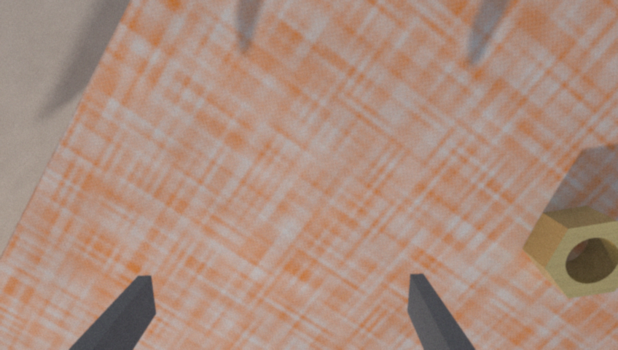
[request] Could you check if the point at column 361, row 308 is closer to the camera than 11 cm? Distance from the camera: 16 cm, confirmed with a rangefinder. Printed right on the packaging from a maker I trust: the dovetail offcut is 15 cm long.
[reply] no
